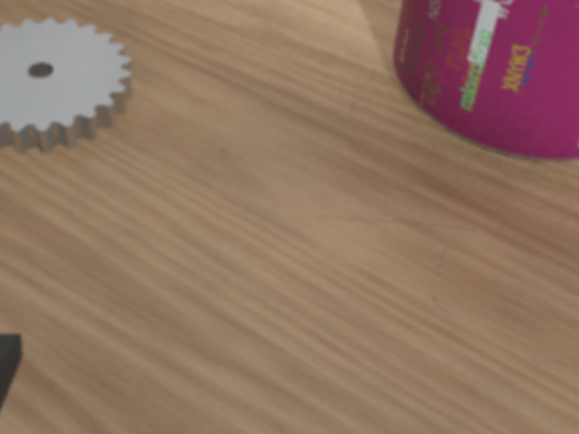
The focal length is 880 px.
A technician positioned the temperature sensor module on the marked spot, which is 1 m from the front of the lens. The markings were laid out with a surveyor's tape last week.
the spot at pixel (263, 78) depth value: 0.246 m
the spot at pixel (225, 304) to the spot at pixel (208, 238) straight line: 0.019 m
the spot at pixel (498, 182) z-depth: 0.225 m
